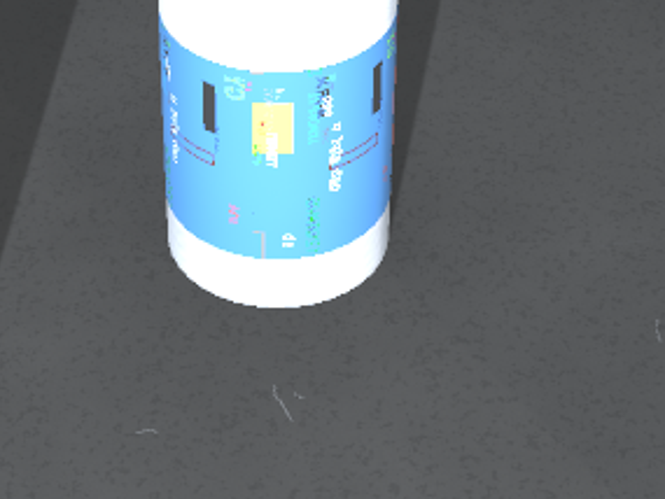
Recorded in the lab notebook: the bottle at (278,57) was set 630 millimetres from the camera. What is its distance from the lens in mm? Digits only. 630
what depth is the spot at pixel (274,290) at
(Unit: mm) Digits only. 687
